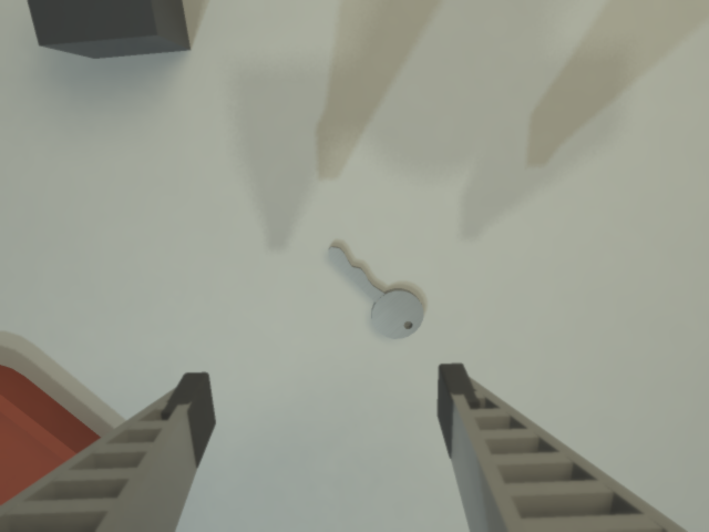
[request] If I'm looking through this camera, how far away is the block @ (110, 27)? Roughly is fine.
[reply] 15 cm
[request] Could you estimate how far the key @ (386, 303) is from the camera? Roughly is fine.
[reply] 22 cm
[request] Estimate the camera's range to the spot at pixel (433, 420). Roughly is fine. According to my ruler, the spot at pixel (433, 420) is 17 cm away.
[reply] 17 cm
